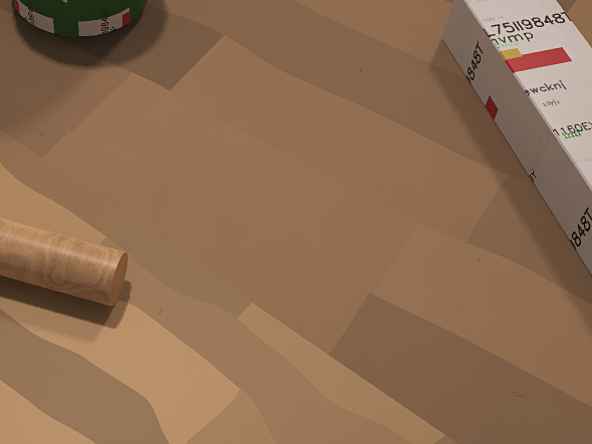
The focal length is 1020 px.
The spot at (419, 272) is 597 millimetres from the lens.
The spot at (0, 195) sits 593 millimetres from the camera.
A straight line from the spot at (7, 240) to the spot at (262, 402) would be 161 millimetres long.
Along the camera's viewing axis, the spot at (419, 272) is 597 millimetres out.
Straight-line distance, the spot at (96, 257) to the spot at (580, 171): 276 millimetres.
